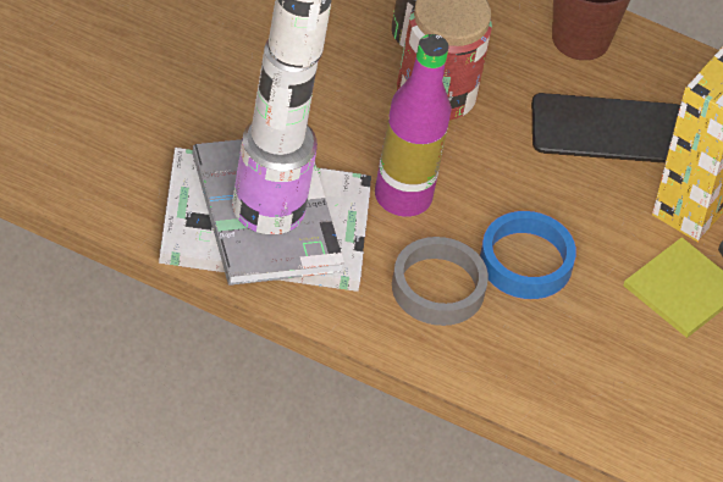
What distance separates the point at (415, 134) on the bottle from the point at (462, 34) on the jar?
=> 0.14 m
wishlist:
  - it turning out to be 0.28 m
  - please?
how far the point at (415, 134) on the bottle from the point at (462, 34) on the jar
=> 0.14 m
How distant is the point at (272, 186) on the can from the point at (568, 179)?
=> 0.36 m
